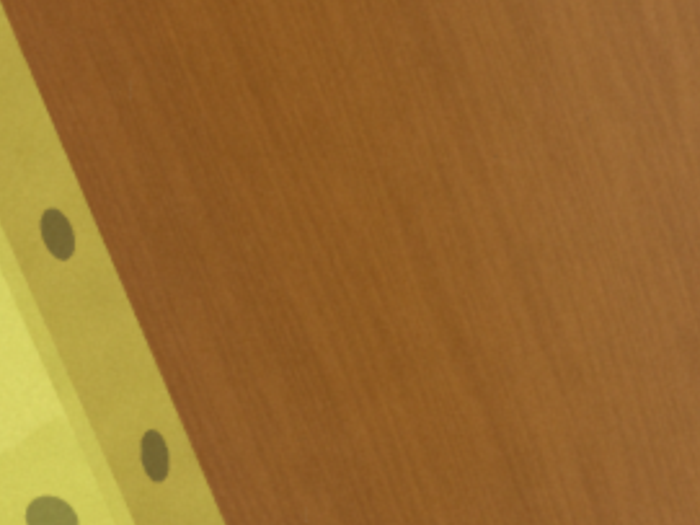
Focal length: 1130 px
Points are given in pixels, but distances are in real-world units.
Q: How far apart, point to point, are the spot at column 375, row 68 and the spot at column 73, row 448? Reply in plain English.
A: It's about 69.9 cm.
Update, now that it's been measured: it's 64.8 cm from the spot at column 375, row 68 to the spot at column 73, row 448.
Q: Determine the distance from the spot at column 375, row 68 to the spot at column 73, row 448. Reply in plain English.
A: It's 64.8 cm.
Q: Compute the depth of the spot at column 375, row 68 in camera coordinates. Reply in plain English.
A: Depth: 80.8 cm.
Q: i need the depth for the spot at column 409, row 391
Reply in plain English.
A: Depth: 88.9 cm.
